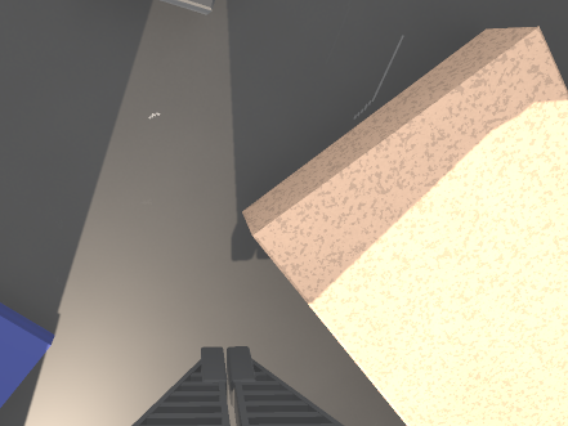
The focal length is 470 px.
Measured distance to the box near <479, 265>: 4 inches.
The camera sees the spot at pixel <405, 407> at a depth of 4 inches.
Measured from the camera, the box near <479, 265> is 4 inches away.
